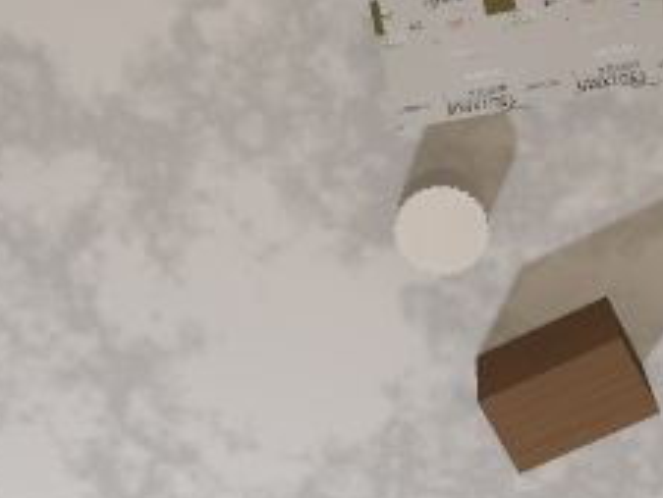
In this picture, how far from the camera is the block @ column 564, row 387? 395 mm
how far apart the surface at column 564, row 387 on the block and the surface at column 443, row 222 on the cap 88 mm
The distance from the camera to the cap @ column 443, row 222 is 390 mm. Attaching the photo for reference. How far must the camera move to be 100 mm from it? 290 mm
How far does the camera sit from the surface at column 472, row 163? 404 mm
